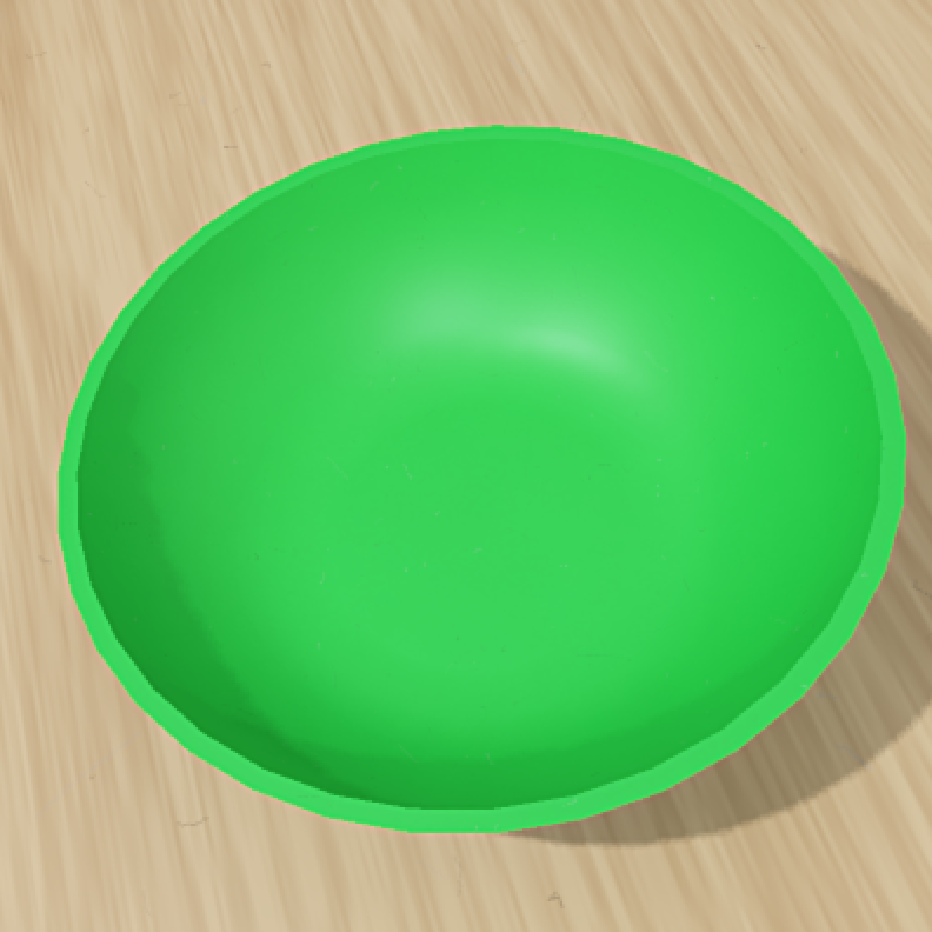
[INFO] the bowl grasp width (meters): 0.12
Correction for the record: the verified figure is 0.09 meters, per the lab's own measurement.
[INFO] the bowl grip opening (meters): 0.09
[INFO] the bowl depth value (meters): 0.19
